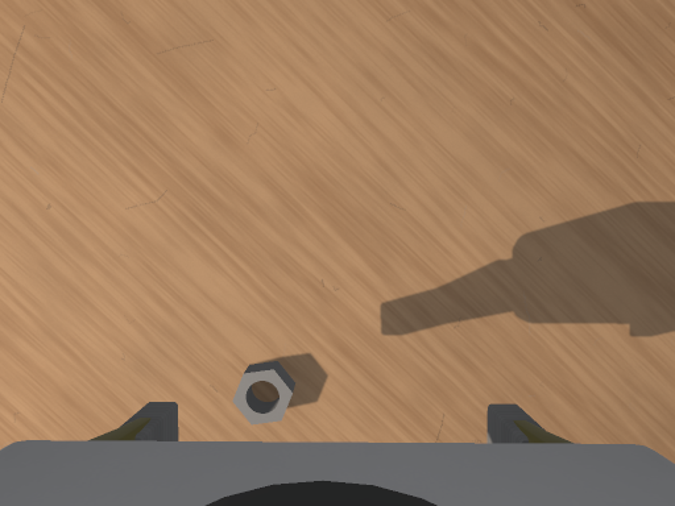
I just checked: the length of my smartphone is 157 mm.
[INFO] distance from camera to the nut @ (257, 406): 208 mm
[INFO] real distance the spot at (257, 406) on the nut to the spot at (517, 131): 189 mm
